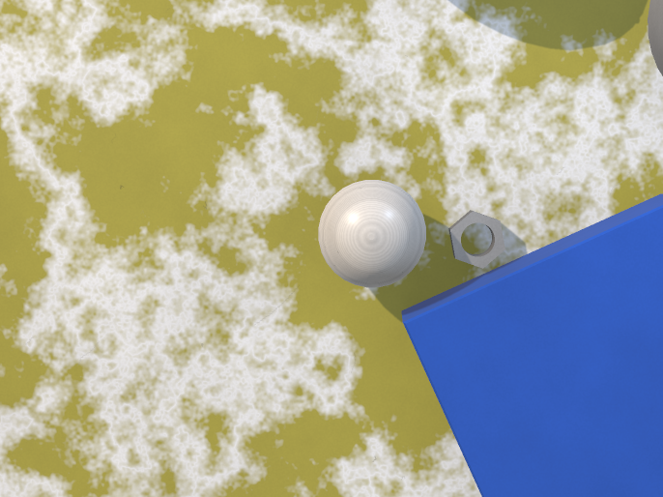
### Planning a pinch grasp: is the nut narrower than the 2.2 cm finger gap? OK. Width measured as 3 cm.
No.

